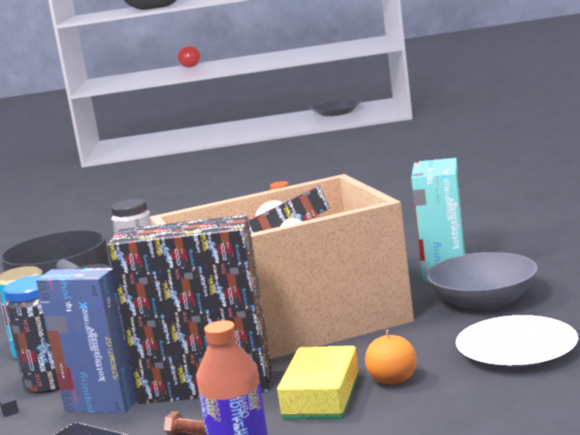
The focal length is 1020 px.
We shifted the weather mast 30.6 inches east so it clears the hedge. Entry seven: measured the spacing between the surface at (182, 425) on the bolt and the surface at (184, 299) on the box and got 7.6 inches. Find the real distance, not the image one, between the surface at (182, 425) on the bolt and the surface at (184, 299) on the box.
7.6 inches.
